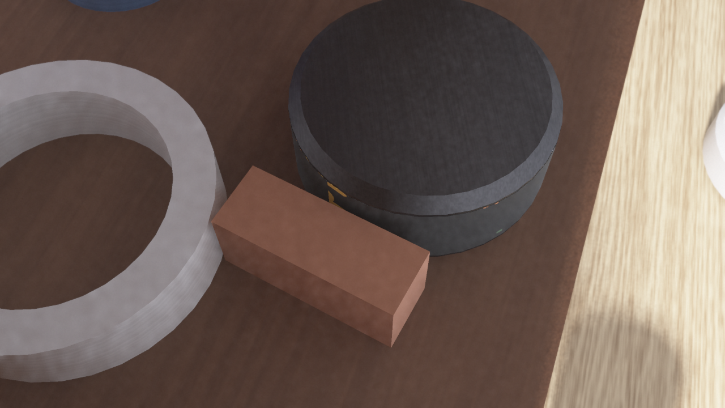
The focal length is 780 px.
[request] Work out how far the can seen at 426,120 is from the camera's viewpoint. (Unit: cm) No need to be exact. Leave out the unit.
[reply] 23
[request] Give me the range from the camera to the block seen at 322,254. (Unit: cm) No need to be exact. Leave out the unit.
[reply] 22
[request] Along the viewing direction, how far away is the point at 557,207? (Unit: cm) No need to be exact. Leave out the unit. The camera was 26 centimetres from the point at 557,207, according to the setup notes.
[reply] 26
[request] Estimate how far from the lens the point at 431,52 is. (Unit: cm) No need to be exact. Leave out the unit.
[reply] 25
